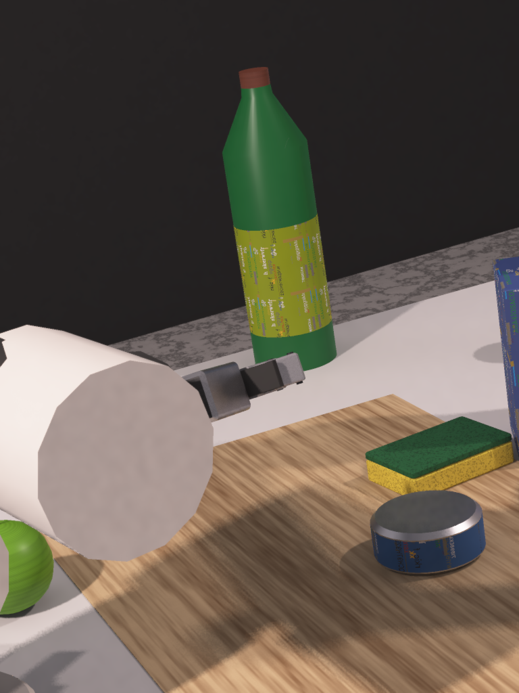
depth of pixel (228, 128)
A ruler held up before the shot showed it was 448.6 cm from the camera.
448.6 cm.
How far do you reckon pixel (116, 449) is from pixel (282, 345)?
About 89.3 cm.
